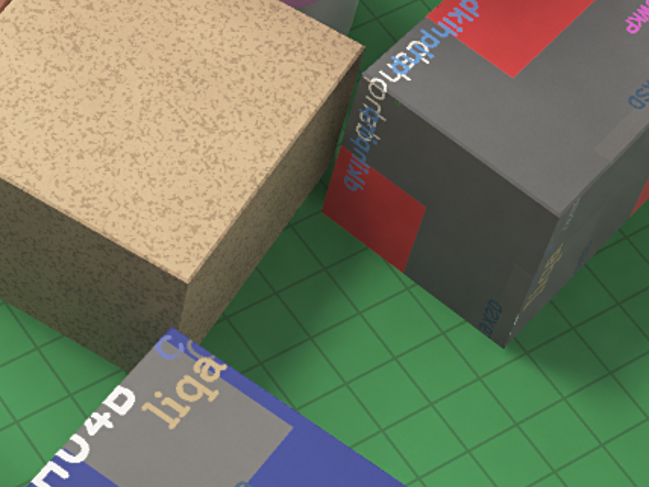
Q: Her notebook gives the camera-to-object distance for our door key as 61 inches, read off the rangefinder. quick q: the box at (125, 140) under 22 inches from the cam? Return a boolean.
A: False
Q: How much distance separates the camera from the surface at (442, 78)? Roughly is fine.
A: 29 inches
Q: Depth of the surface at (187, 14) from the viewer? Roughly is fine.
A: 29 inches
